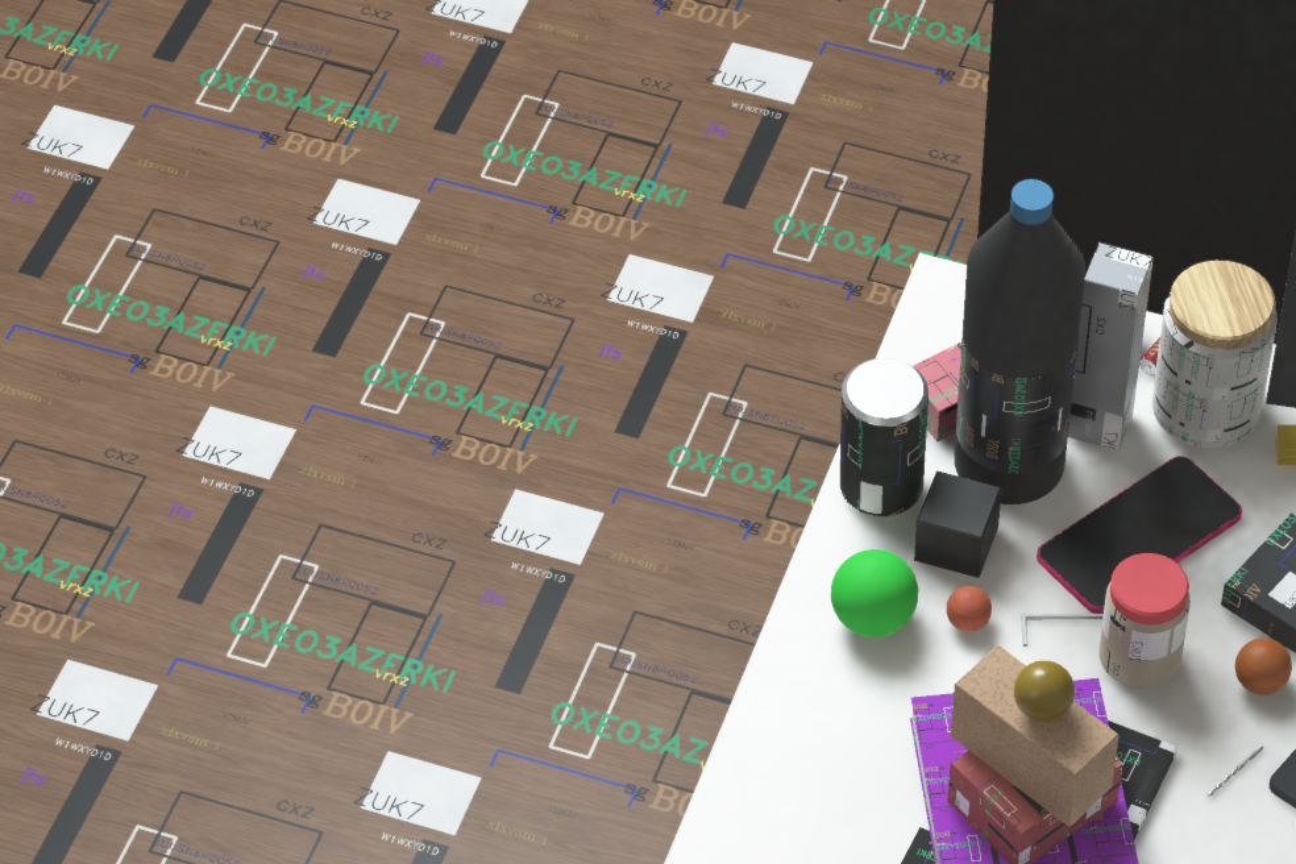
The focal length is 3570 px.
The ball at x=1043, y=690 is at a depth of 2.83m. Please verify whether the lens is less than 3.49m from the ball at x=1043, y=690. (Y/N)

Y

